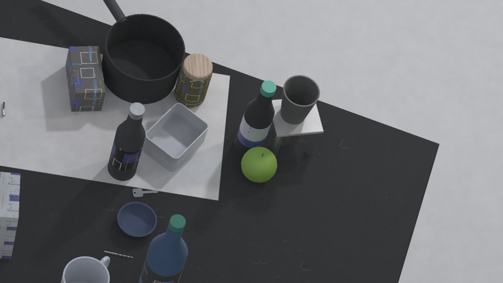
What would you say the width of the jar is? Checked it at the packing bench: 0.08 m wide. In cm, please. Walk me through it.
Actual span = 8.0 cm (from the question)
Answer: 8.0 cm
